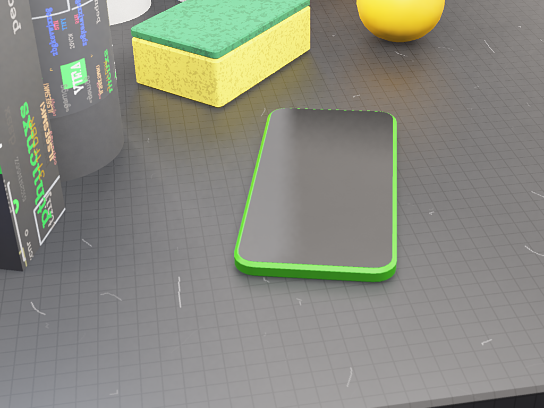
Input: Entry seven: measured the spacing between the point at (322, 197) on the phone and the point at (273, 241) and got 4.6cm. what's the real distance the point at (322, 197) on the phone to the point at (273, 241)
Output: 4.6cm, going by the figure you gave.
